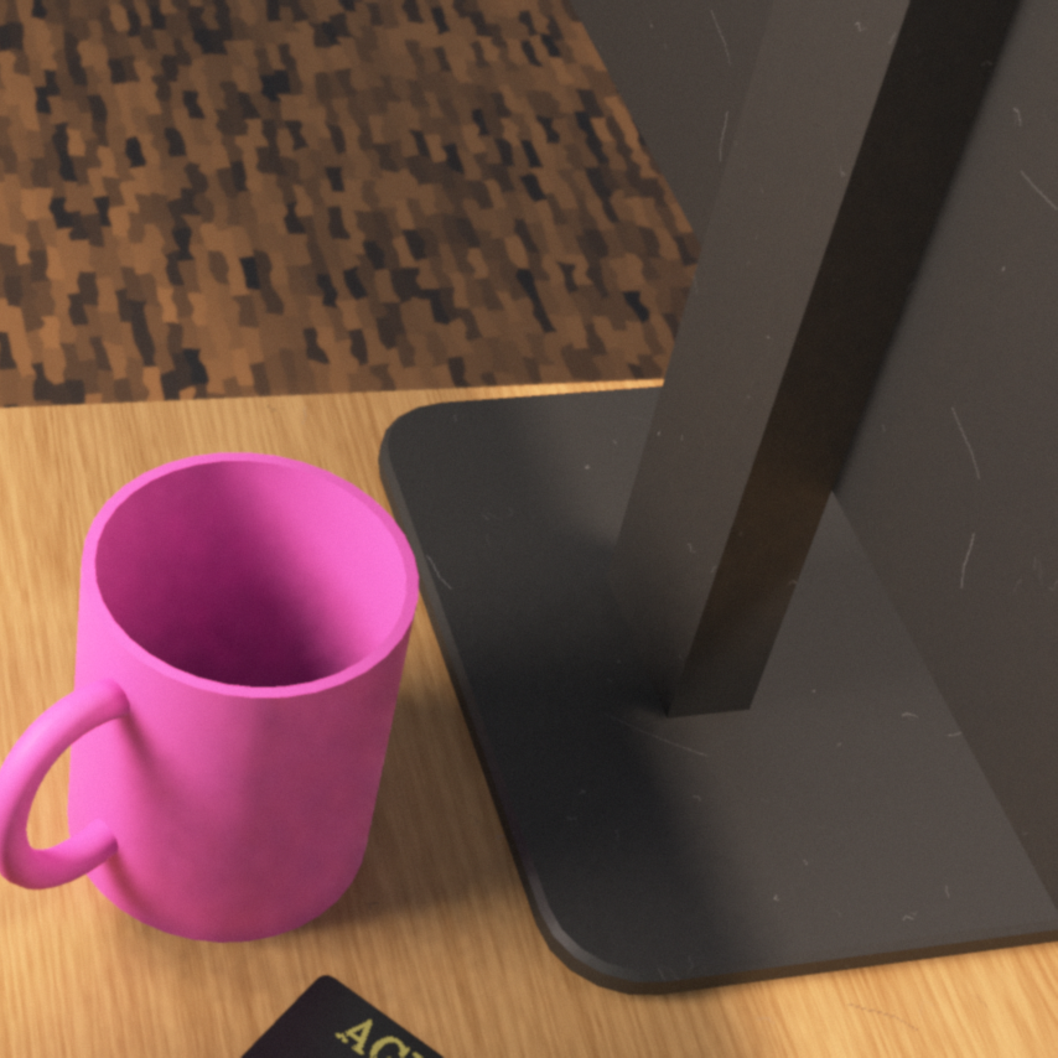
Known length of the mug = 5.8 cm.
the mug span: 5.8 cm
